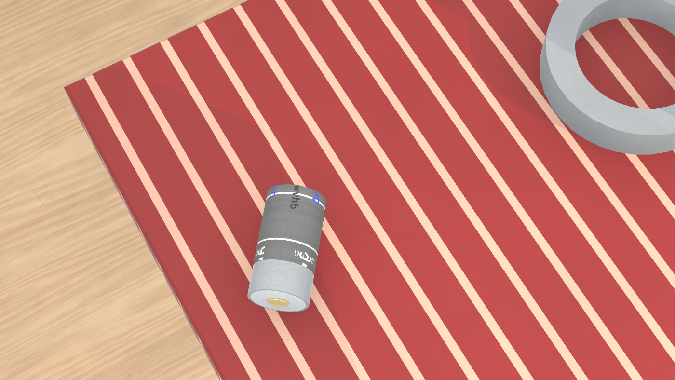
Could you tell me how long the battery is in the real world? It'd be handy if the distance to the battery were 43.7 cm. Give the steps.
Depth: about 62.1 cm
Edges: (276, 310), (298, 185)
Span in pixels = sqrt((298 - 276)^2 + (310 - 185)^2) = 127 px
Focal length: about 1170 px
Actual span = depth * span in pixels / focal length = 62.1 * 127 / 1170 = 6.7 cm
